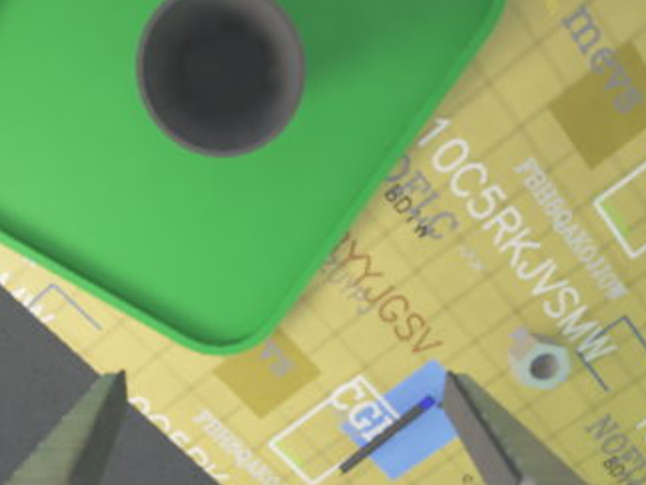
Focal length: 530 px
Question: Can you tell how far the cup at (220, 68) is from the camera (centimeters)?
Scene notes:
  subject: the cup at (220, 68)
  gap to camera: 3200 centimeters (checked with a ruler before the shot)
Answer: About 29.9 centimeters, going by the photo. Is 3200 centimeters a typo?

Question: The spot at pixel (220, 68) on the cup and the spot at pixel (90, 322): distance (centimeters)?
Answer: 18.6 centimeters

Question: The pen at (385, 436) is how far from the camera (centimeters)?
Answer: 39.2 centimeters

